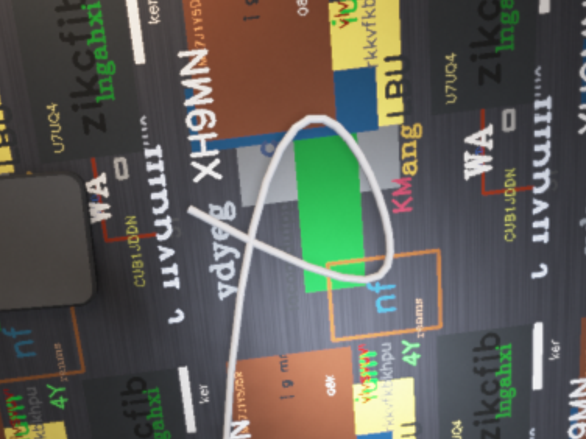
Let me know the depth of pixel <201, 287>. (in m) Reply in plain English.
In camera coordinates, pixel <201, 287> has a depth of 0.252 m.
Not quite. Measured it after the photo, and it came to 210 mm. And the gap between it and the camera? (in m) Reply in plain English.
In camera coordinates, pixel <201, 287> has a depth of 0.21 m.
